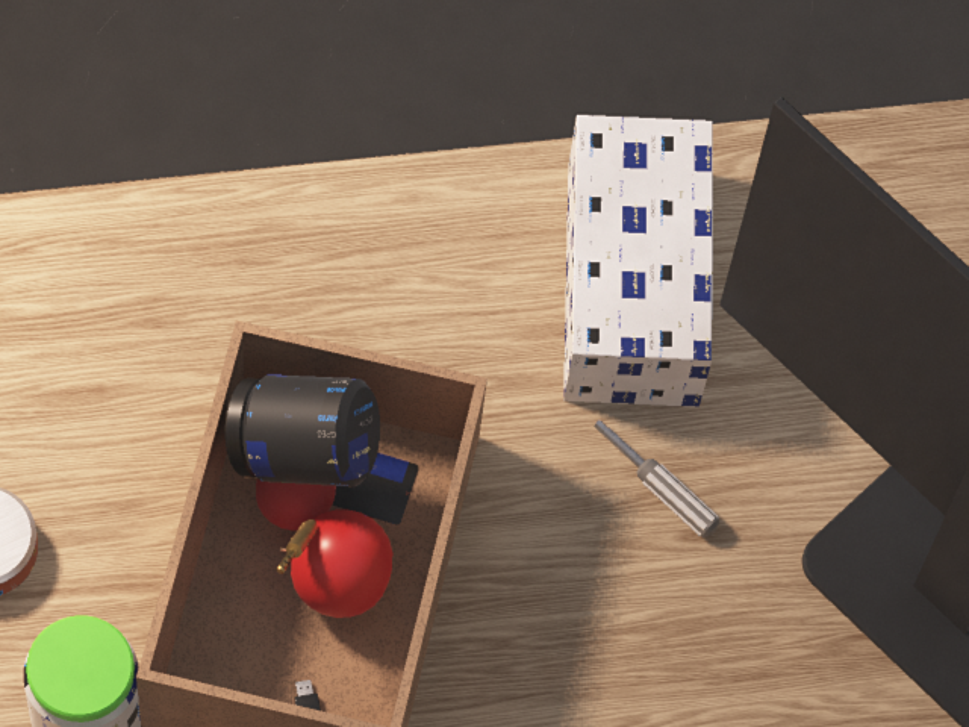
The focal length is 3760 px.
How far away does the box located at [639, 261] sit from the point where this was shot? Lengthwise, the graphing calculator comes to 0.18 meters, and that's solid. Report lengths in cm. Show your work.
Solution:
Physical size: about 22.8 cm
Edges: (636, 404), (642, 119)
Apparent size = sqrt((642 - 636)^2 + (404 - 119)^2) = 285 px
Distance from the camera = focal length * physical size / apparent size = 3760 * 22.8 / 285 = 300.8 cm
